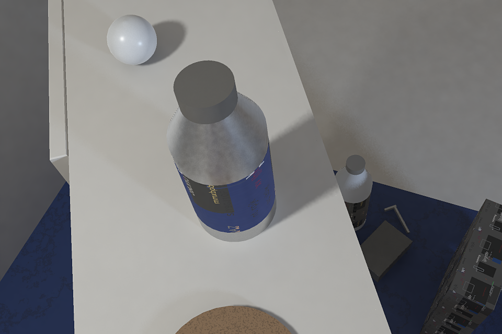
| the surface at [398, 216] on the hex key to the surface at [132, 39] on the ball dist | 703 mm |
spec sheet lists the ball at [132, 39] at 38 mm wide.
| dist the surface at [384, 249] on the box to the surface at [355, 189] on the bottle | 142 mm |
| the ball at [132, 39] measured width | 38 mm |
